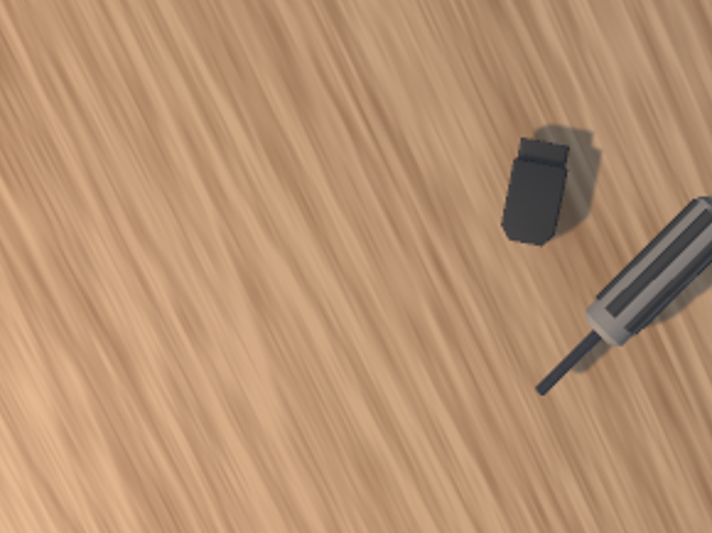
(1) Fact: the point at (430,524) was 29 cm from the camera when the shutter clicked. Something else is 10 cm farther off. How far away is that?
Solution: 39 cm
